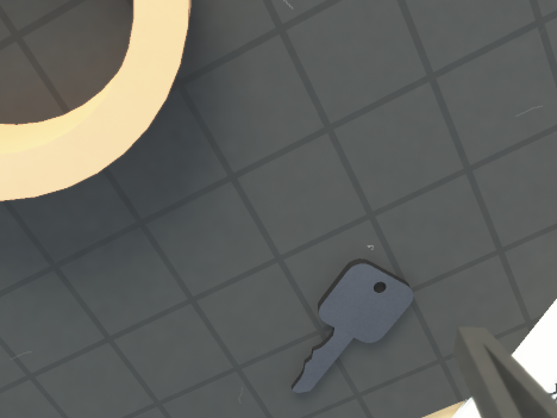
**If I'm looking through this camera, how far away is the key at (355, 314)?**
~0.219 m

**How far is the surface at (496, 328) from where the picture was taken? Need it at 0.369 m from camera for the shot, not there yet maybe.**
~0.23 m

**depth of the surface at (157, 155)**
~0.194 m

